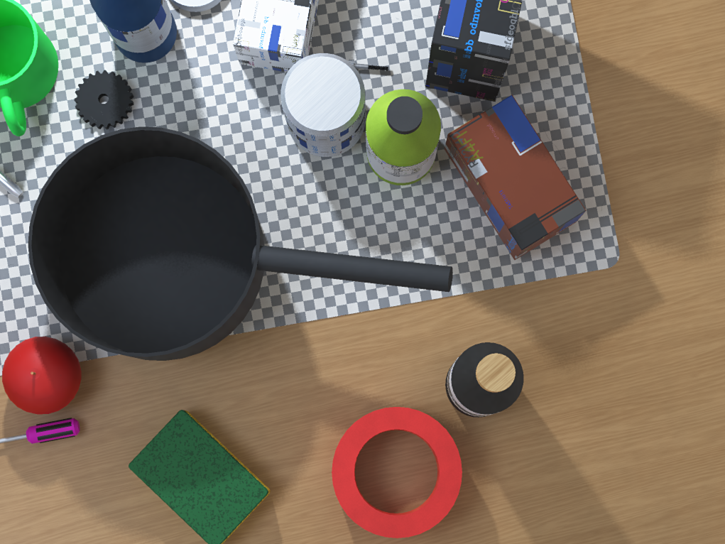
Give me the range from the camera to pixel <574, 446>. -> 5 feet
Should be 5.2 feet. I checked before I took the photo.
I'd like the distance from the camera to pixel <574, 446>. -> 5.2 feet
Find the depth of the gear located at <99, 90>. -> 5.3 feet
